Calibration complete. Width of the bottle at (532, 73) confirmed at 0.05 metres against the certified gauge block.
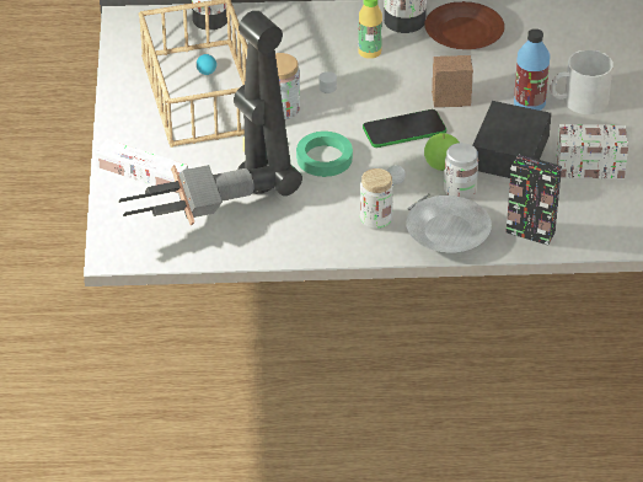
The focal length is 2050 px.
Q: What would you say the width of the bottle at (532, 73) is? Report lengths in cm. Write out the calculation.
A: True size = 5.0 cm (as stated)
There's nothing to calculate: the width is 5.0 cm.
